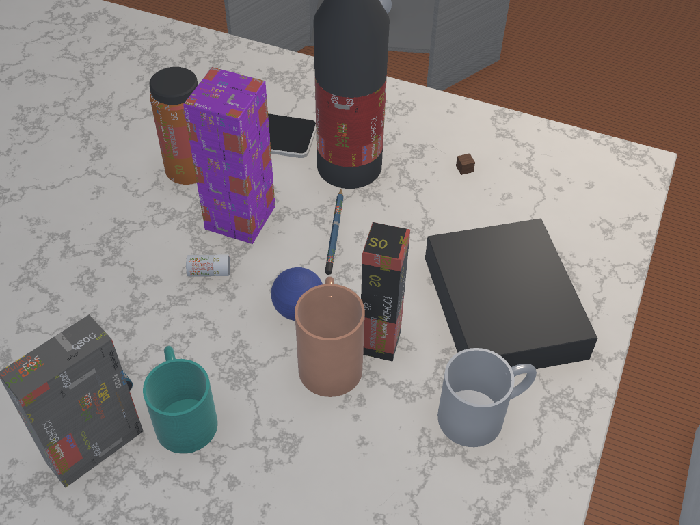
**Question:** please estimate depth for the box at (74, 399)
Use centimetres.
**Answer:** 83.1 cm

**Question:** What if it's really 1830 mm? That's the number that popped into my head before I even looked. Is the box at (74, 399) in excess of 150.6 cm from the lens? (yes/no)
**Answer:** no

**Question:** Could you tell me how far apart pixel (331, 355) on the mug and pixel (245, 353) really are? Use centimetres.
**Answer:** 14.1 cm

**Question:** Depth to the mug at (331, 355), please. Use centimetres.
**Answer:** 91.8 cm

